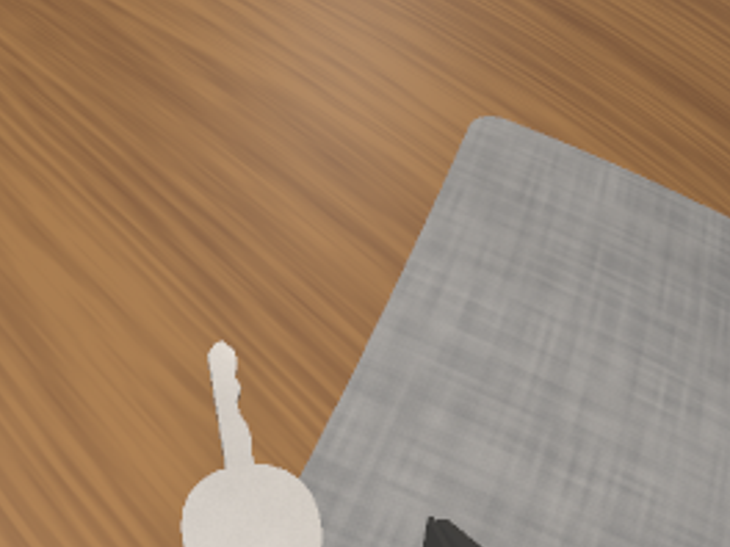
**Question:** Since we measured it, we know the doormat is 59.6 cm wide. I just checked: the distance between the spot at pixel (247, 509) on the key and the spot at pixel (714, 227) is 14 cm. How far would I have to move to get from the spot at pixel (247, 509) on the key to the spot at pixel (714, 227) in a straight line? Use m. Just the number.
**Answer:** 0.14

